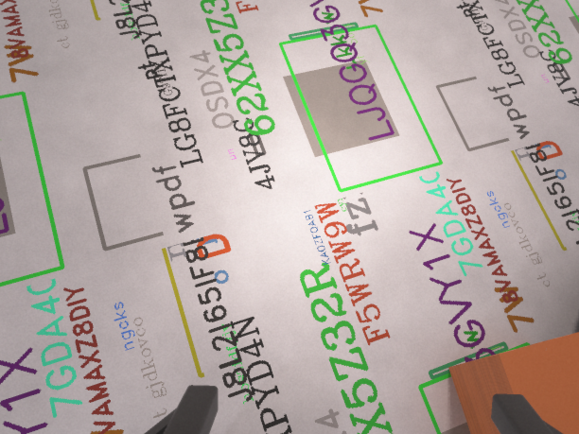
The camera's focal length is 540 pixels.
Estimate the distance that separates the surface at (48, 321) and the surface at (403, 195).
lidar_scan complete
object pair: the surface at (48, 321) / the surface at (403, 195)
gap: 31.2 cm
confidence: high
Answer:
31.2 cm
